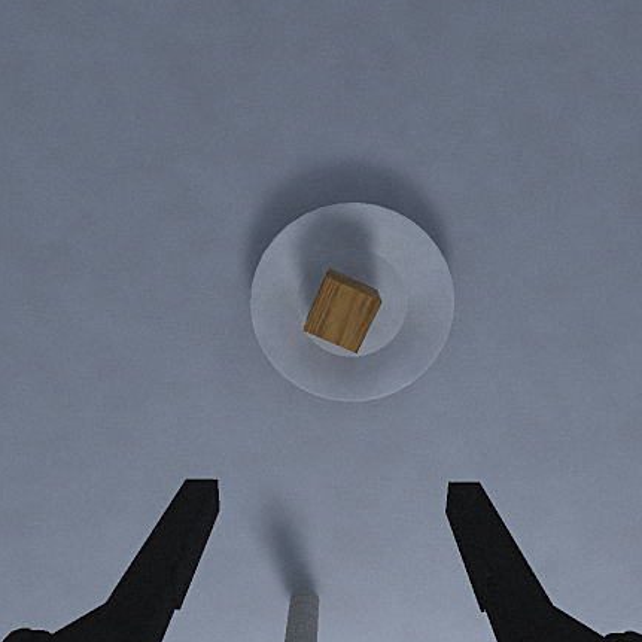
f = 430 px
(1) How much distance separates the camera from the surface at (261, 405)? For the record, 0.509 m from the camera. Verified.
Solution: You said it's 0.509 m.
